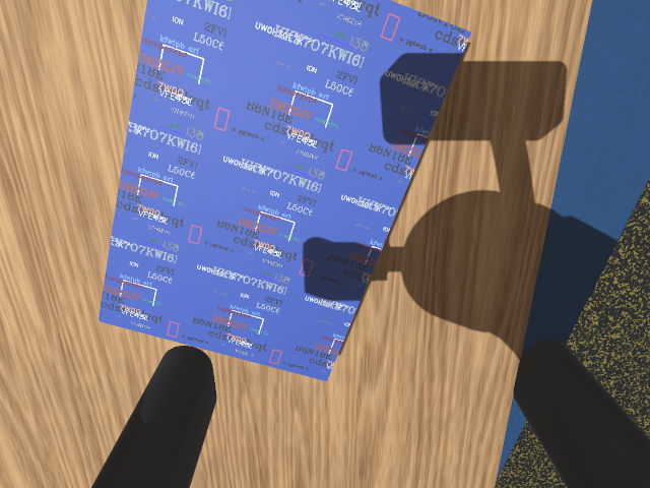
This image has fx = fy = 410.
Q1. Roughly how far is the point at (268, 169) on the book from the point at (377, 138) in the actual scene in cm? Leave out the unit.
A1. 4.7

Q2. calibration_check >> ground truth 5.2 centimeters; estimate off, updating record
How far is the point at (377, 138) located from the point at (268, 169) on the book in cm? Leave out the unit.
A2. 5.2

